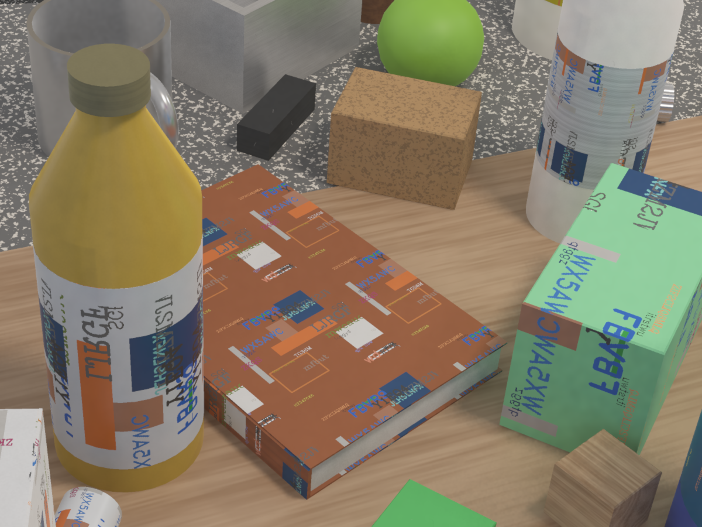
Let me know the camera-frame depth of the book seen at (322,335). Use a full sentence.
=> The book seen at (322,335) sits 65.5 centimetres from the camera.
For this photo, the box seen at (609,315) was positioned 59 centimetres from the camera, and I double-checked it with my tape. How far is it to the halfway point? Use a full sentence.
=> Going by the figure you gave, it's 29.5 centimetres.
